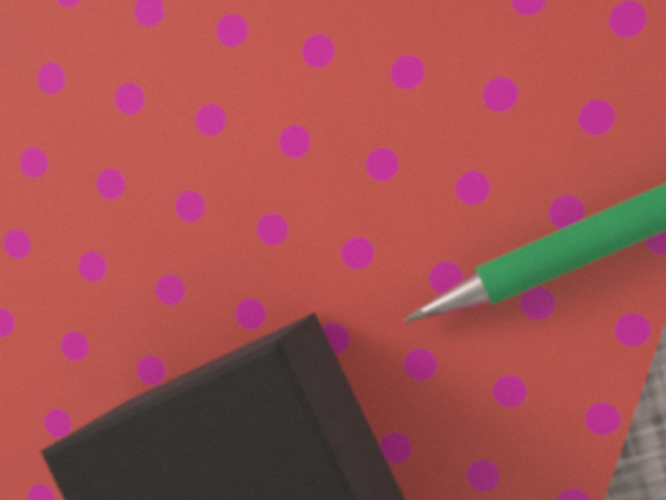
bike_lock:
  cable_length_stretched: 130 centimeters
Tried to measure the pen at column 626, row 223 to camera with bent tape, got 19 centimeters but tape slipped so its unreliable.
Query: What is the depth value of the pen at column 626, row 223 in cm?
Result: 15.4
